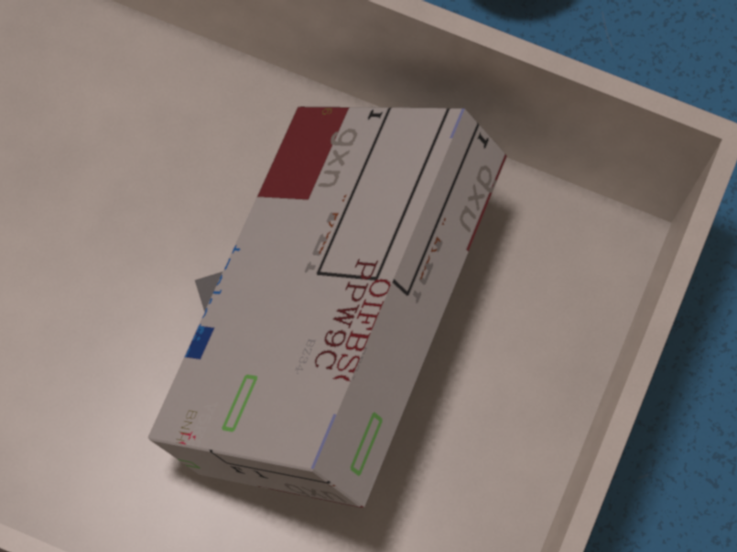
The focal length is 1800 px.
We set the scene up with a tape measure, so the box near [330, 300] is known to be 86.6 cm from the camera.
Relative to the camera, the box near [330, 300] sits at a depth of 86.6 cm.
